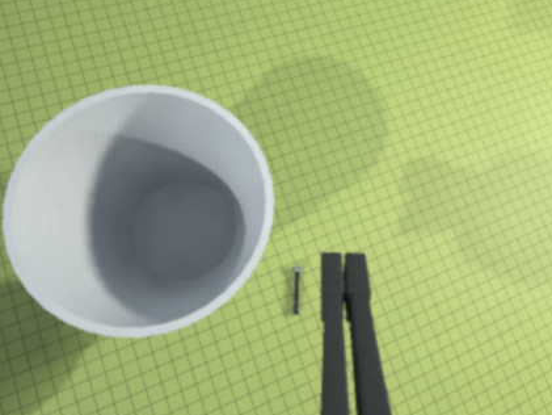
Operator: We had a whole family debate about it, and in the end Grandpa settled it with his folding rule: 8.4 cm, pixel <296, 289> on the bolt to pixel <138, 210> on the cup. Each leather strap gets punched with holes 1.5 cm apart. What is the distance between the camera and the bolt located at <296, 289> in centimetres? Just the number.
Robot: 19
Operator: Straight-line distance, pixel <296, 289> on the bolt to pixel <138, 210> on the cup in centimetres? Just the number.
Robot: 8.4
